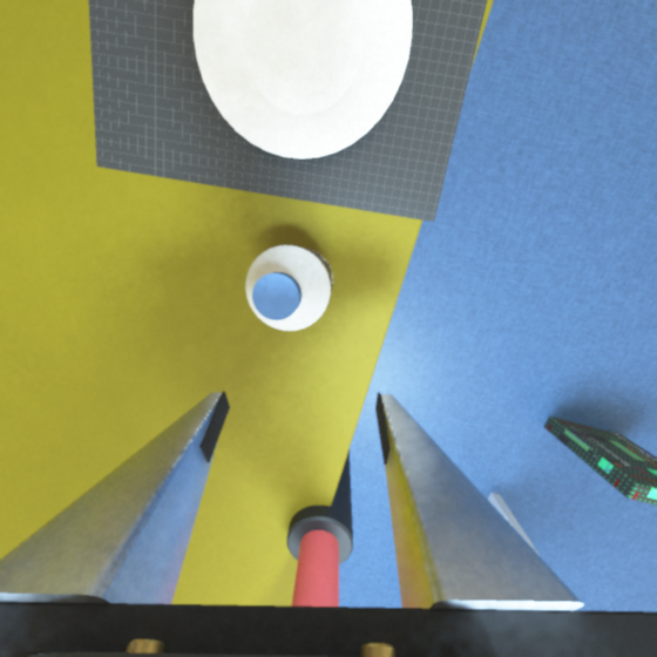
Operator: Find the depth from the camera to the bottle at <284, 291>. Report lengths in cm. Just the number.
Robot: 17.6
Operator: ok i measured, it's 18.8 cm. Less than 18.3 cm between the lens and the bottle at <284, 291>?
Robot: nope
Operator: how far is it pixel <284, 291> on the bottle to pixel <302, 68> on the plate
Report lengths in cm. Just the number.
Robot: 24.2
